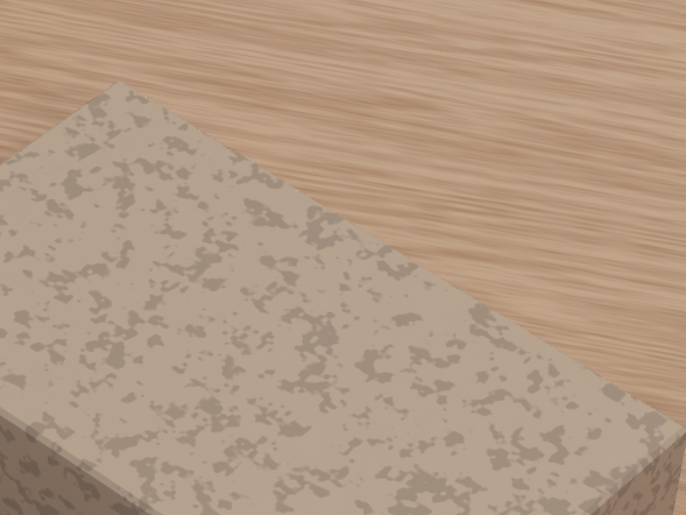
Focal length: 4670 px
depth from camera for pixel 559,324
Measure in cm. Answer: 85.2
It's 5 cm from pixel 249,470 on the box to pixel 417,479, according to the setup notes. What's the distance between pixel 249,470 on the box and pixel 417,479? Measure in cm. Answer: 5
